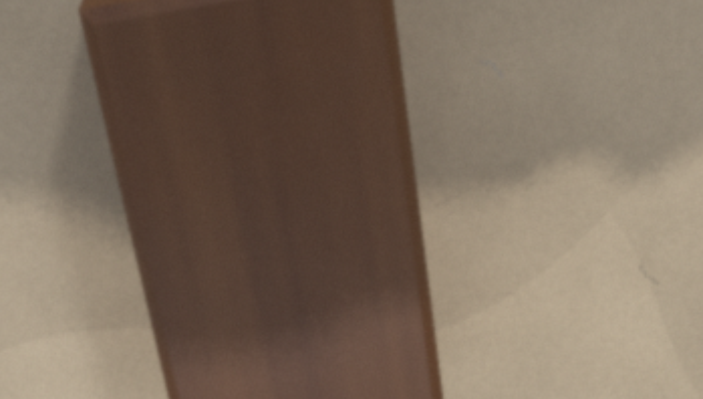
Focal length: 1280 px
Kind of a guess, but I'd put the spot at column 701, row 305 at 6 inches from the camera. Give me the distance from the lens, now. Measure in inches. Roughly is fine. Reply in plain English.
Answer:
Close to 7 inches.
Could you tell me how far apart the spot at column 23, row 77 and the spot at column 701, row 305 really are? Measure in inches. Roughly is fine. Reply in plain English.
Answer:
4 inches or so.
